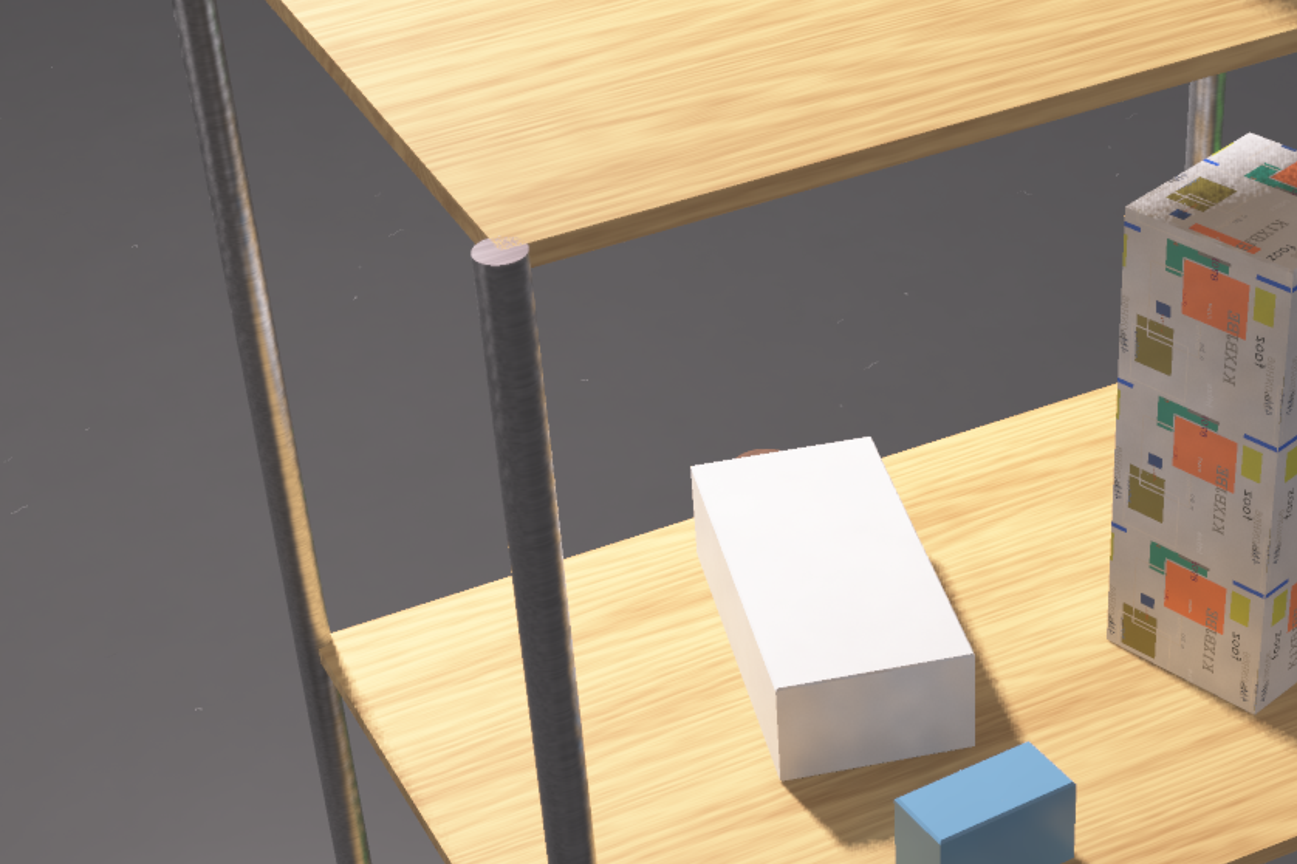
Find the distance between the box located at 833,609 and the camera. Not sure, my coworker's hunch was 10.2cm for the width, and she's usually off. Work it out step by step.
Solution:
Actual size ≈ 8.2 cm
Opposite edges: (731, 643), (932, 569)
Apparent size = √((932 − 731)² + (643 − 569)²) = 214 px
Focal length ≈ 2790 px
Distance from the camera = focal length × actual size ÷ apparent size = 2790 × 8.2 ÷ 214 = 106.9 cm
